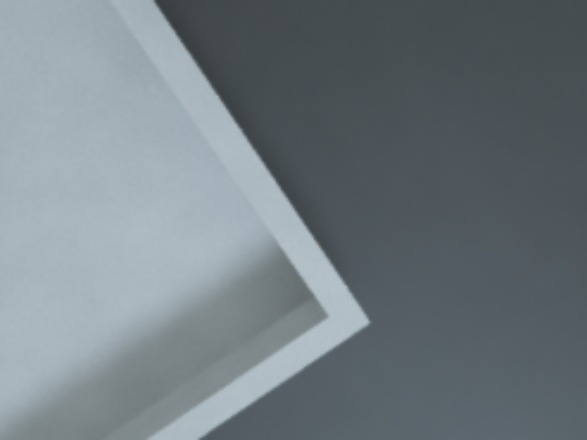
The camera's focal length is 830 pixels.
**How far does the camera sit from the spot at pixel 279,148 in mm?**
210

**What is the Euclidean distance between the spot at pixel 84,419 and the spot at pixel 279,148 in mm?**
86

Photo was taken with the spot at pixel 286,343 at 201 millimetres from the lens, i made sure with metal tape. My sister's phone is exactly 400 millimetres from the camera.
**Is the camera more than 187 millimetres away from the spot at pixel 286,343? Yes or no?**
Yes.

